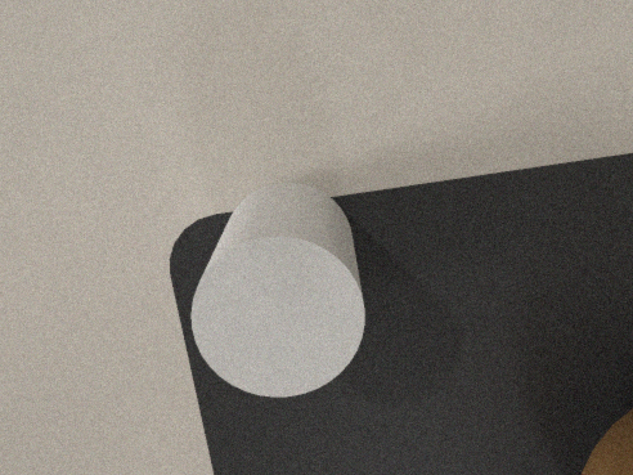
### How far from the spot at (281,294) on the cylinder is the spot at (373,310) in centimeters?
Approximately 4.8 centimetres.

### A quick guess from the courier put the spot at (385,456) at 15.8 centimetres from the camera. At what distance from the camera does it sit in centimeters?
Maybe 16.4 centimetres.

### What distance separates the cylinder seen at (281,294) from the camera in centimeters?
The cylinder seen at (281,294) sits about 11.1 centimetres away.

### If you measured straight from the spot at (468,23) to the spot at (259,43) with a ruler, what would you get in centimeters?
Around 4.2 centimetres.

